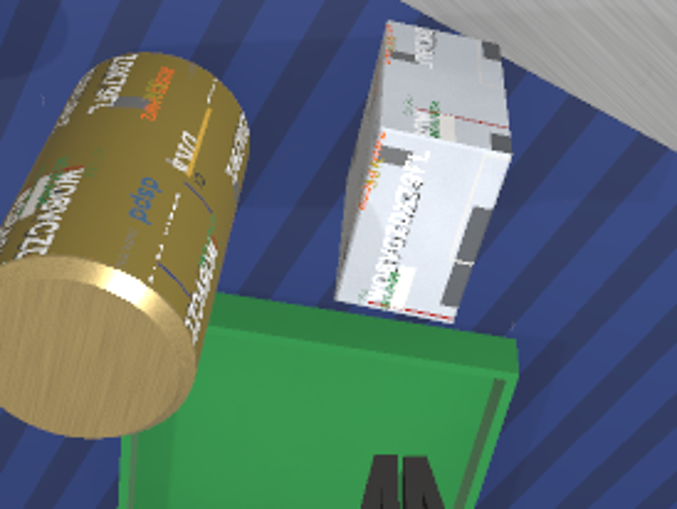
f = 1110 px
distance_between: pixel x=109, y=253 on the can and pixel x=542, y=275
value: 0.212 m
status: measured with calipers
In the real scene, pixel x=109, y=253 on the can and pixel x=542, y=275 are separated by 0.212 m, point to point.
